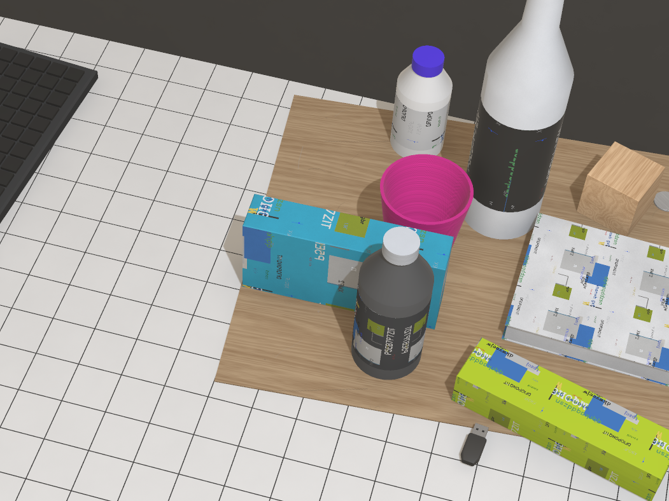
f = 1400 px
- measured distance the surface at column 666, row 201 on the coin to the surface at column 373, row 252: 36cm
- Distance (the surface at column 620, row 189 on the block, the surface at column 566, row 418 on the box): 25.5cm
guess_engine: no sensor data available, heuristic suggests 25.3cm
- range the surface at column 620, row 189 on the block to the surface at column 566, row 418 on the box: 25.5cm
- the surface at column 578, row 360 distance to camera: 124.5cm
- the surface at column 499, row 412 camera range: 118.6cm
